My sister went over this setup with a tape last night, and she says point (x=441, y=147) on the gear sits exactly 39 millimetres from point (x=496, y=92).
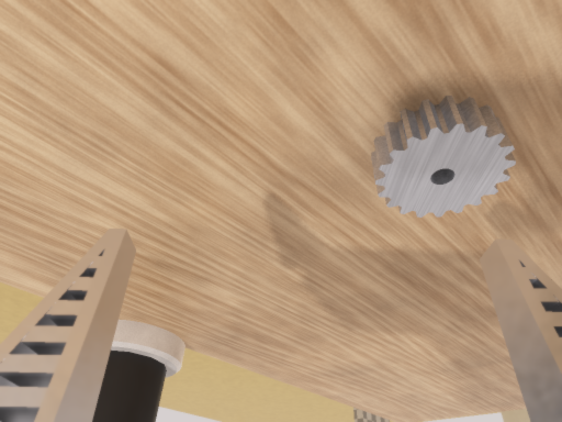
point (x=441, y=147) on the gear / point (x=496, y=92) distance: 39 millimetres.
